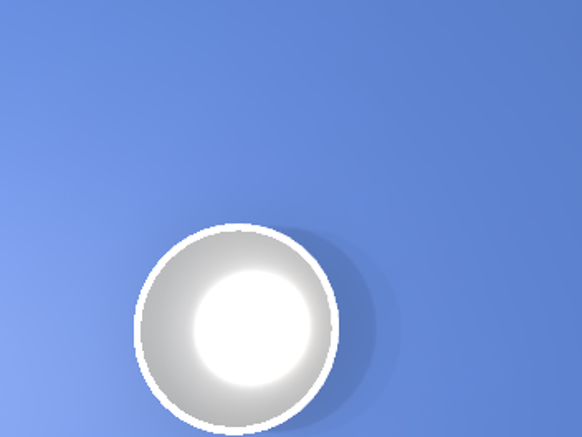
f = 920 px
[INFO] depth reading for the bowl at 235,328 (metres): 0.417
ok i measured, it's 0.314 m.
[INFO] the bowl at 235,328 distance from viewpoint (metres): 0.314
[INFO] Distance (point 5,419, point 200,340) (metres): 0.076
